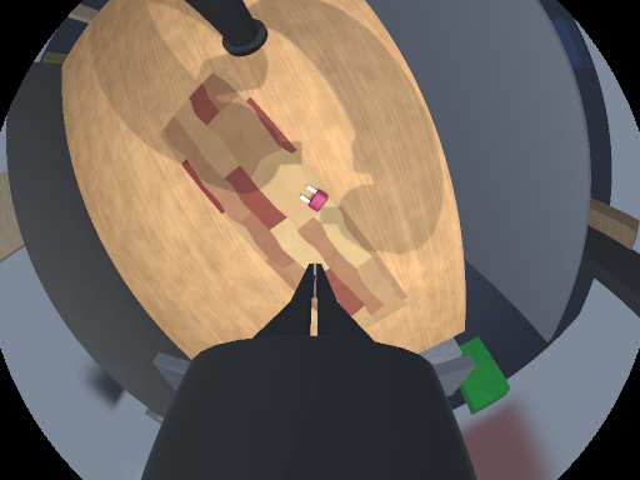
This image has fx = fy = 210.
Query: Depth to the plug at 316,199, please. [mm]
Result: Its depth is about 373 mm.
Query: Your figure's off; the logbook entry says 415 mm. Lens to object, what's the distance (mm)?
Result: The depth is 415 mm.
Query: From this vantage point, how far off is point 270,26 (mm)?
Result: The depth is 280 mm.
